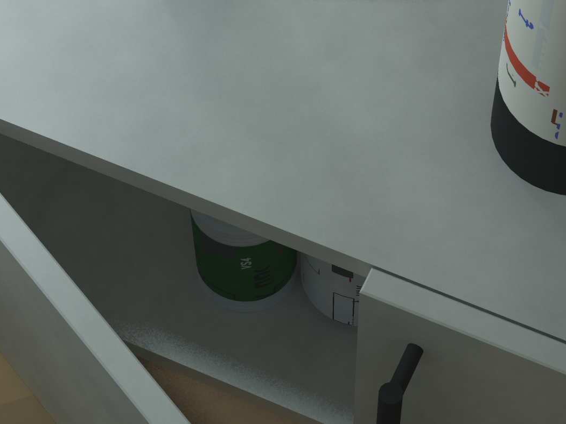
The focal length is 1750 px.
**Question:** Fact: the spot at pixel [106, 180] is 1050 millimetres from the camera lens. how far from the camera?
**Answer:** 1050 millimetres

